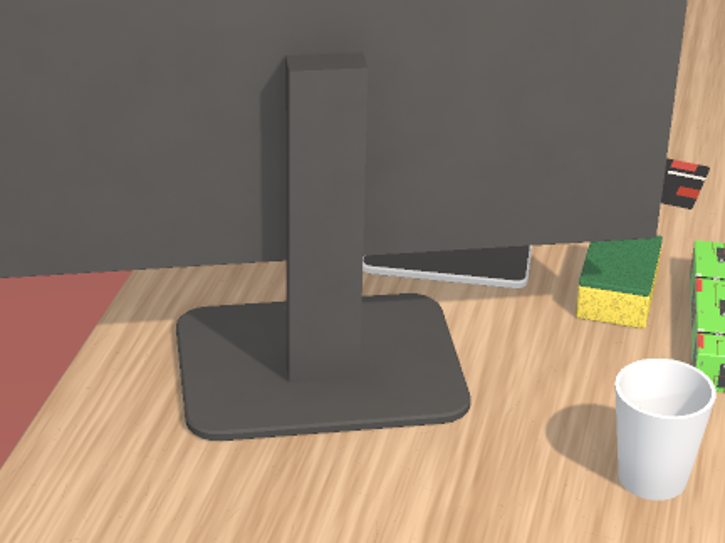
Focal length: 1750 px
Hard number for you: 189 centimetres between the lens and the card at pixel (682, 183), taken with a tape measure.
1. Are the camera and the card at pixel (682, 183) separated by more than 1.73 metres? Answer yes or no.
Yes
